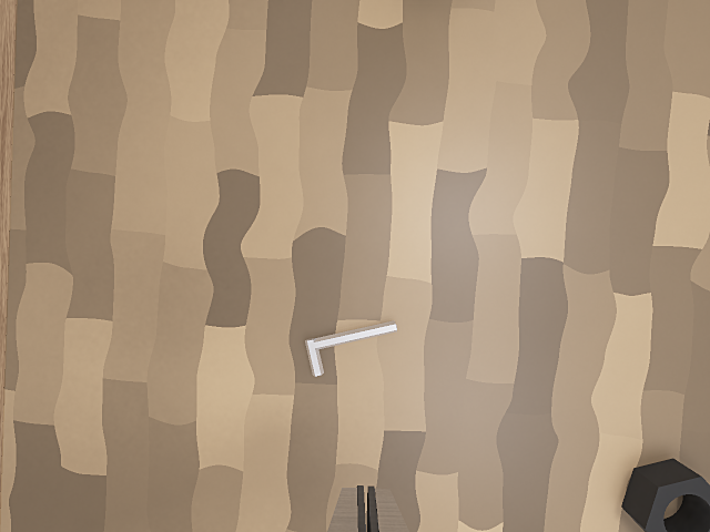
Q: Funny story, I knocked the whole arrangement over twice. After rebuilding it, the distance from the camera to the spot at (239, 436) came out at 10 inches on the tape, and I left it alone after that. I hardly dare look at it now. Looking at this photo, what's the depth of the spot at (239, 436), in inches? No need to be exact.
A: 10
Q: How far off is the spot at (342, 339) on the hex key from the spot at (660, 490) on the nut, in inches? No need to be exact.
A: 7
